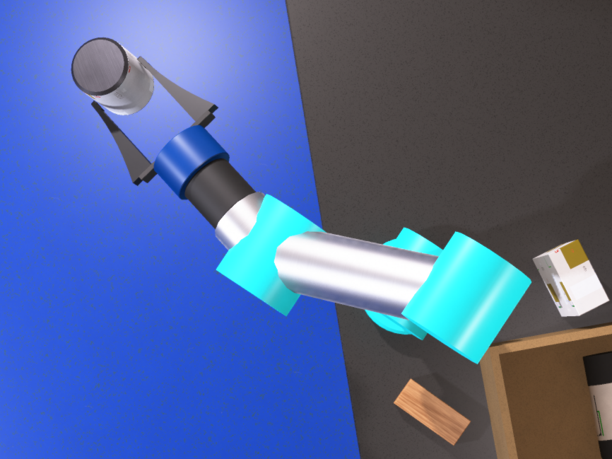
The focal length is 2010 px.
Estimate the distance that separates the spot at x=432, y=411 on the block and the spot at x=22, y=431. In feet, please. 3.9 feet.
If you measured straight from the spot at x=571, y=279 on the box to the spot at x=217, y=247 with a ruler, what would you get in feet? 4 feet.
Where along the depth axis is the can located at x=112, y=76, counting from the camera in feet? 8.1 feet.
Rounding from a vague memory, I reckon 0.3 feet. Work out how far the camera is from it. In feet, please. 8.1 feet.
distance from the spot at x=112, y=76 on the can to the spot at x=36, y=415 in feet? 4.5 feet.
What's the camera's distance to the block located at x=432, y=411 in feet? 9 feet.
